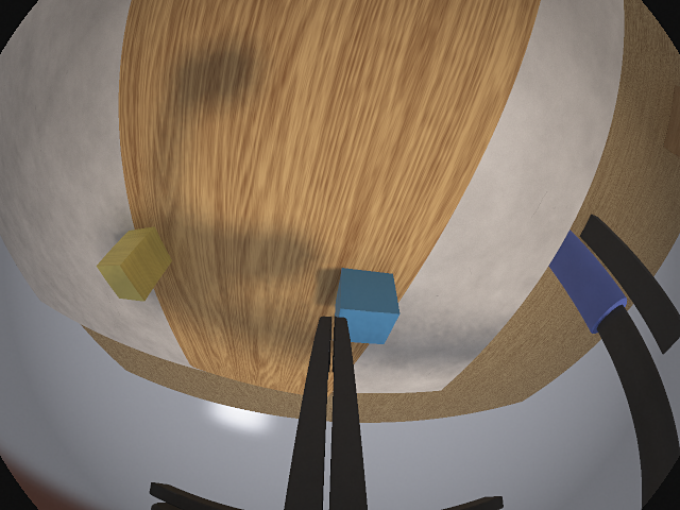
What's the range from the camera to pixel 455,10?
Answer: Maybe 72 mm.
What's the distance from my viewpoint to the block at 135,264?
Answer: 144 mm from the camera.
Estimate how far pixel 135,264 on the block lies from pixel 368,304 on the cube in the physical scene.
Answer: That's roughly 180 mm.
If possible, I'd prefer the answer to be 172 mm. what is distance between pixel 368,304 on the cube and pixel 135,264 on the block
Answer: I'd say 180 mm.
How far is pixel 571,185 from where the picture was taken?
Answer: It's roughly 127 mm from the lens.
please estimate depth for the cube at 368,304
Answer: Its depth is about 161 mm.
